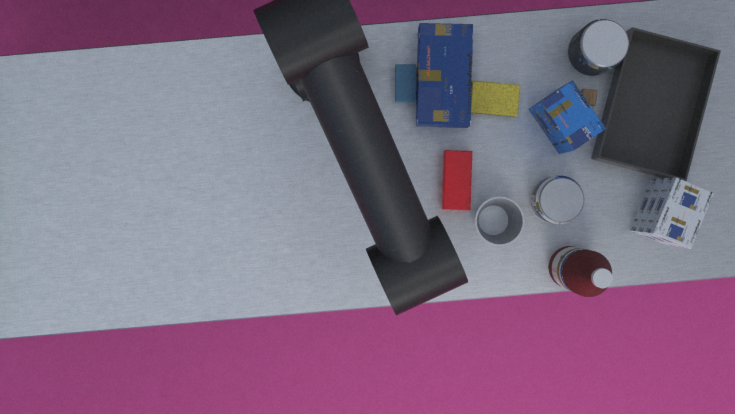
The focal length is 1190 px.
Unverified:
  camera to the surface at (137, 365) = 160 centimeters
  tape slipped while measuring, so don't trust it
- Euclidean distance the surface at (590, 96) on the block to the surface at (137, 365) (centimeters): 125
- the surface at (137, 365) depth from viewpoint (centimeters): 274
